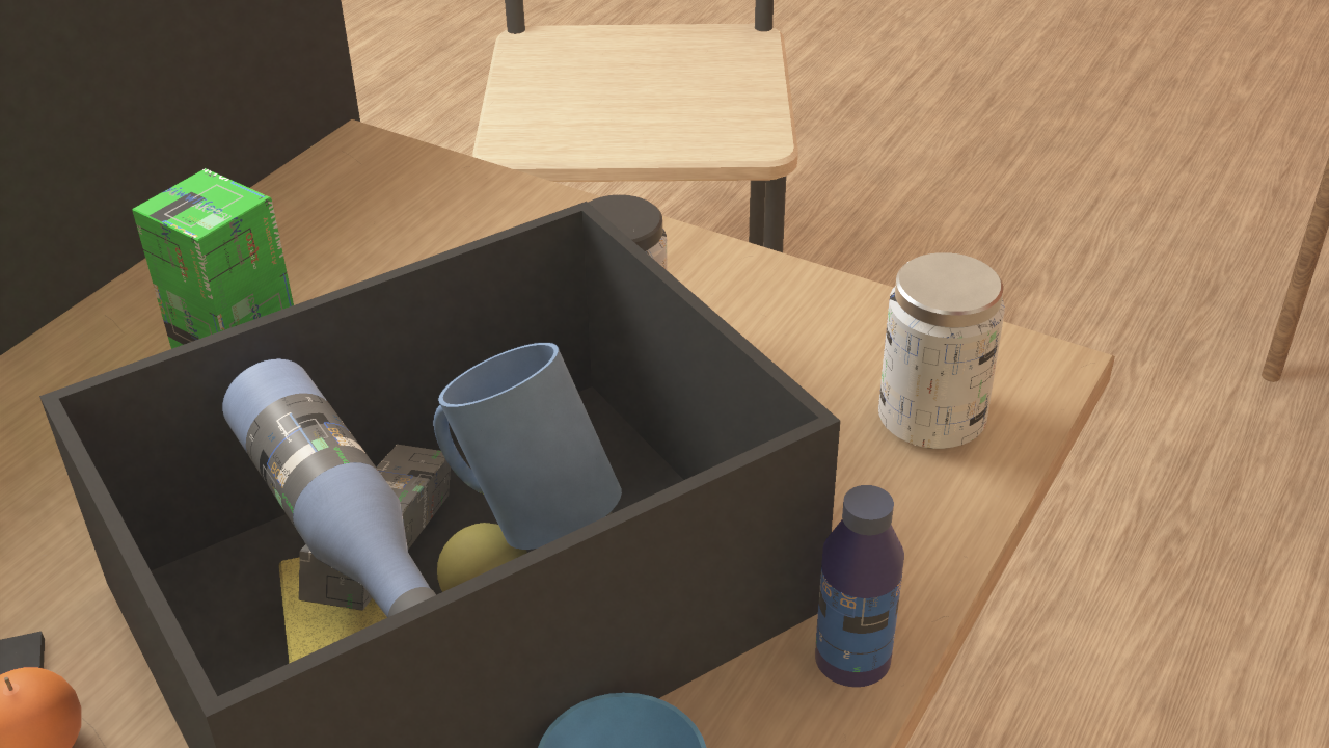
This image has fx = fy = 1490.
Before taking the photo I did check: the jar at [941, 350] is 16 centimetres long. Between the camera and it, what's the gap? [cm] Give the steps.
Actual span = 16.0 cm (as stated)
Edge pixels: (926, 446), (954, 254)
Span in pixels = √((954 - 926)² + (446 - 254)²) = 194 px
Depth = focal length · actual span / span in pixels = 1490 · 16.0 / 194 = 122.9 cm
